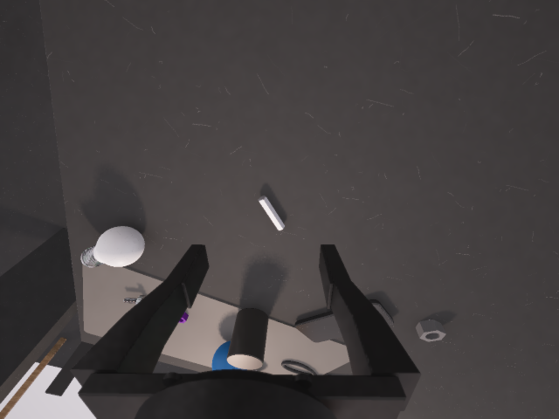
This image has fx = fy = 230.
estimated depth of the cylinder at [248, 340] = 32.6 cm
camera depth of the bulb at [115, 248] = 24.7 cm
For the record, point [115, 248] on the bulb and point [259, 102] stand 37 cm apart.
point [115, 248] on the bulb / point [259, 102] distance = 37 cm
